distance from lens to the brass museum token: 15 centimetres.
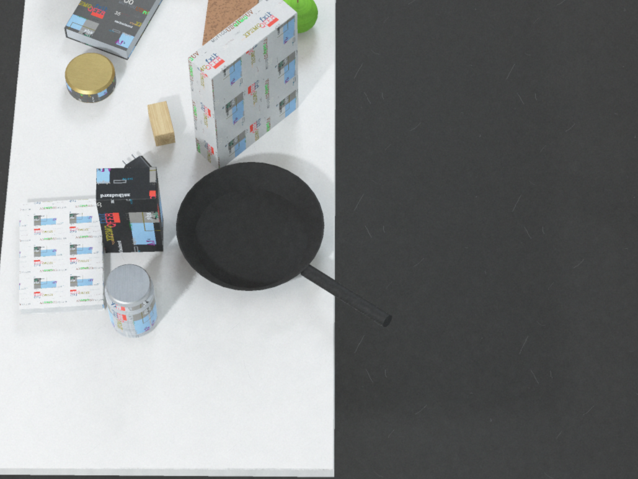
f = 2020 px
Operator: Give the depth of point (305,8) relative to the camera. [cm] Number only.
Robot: 345
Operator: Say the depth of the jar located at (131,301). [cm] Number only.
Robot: 311
